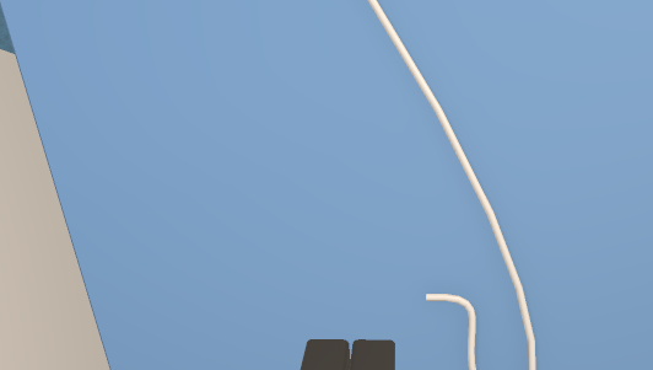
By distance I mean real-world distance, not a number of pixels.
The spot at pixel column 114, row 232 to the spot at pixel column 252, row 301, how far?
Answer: 99 millimeters
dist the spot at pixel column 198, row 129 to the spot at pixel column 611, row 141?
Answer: 272 millimeters
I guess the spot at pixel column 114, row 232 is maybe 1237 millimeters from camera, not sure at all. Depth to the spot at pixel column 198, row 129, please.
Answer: 329 millimeters
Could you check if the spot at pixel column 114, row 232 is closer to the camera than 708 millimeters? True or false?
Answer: true
